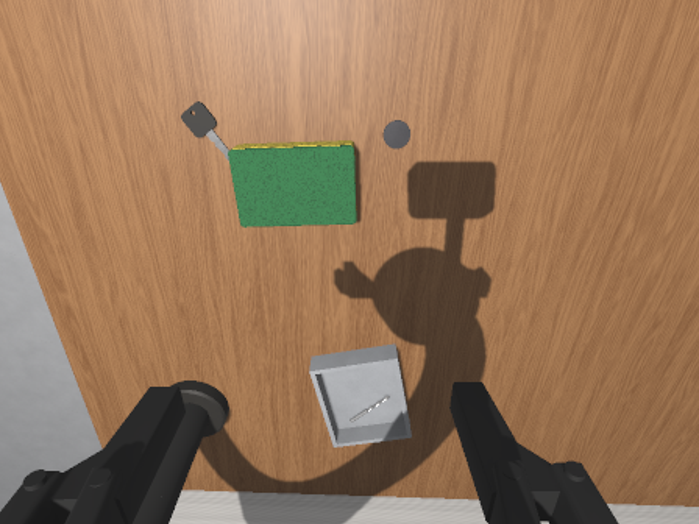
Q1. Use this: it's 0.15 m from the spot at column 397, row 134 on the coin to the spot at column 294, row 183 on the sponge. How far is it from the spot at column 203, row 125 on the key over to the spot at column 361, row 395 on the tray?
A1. 0.521 m

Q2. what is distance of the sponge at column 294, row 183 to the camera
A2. 0.518 m

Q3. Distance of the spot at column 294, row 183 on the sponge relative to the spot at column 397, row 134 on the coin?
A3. 0.15 m

